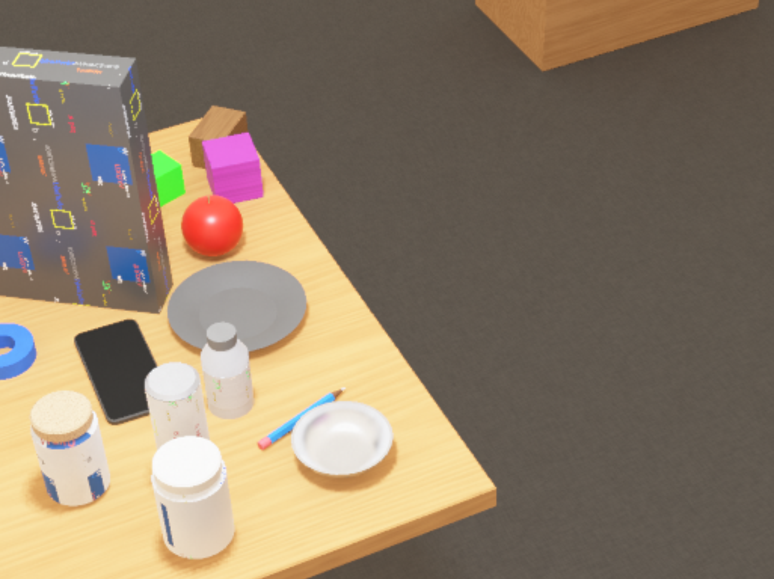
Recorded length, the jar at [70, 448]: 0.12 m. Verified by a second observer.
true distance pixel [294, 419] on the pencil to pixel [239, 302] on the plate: 0.21 m
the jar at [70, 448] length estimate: 0.12 m
